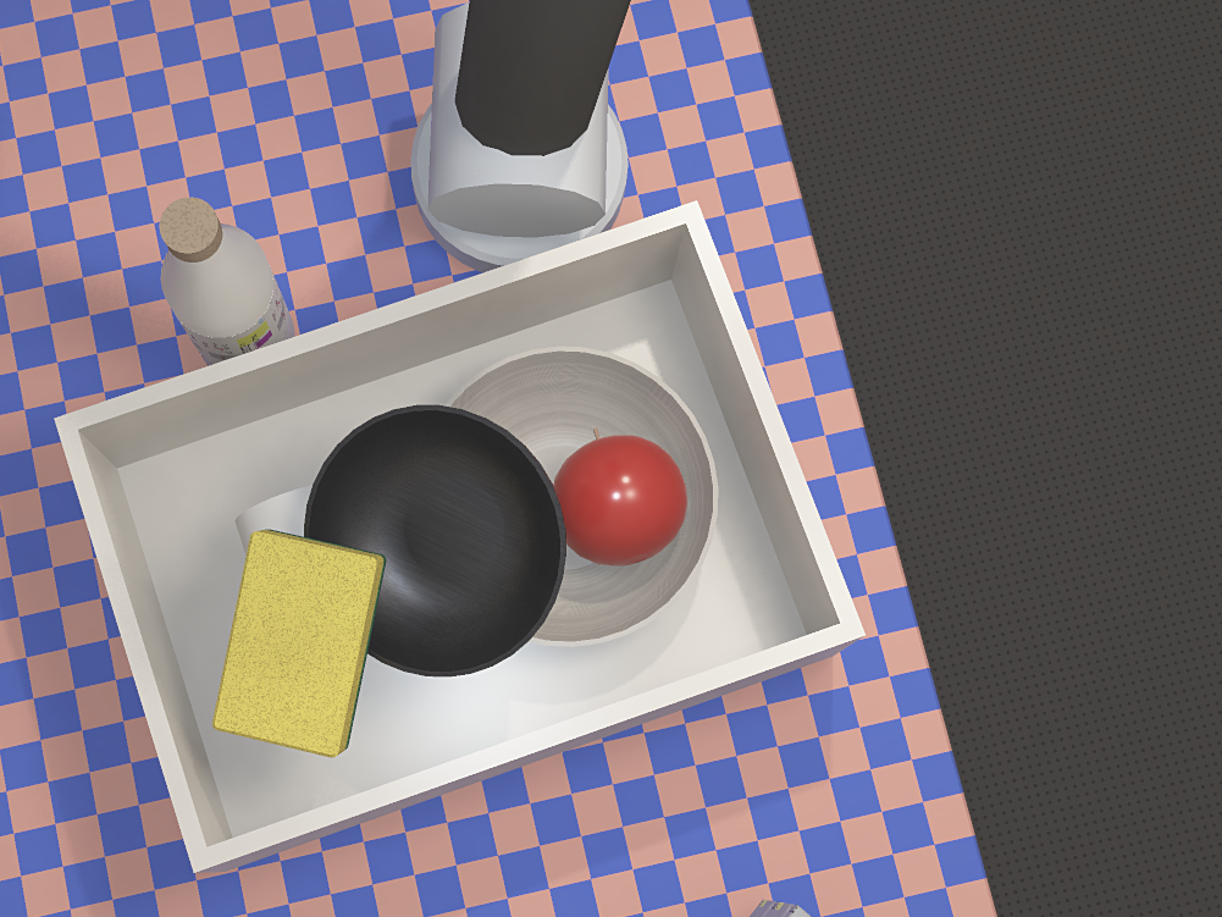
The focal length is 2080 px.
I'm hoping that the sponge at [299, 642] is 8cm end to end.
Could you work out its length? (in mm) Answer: 112 mm
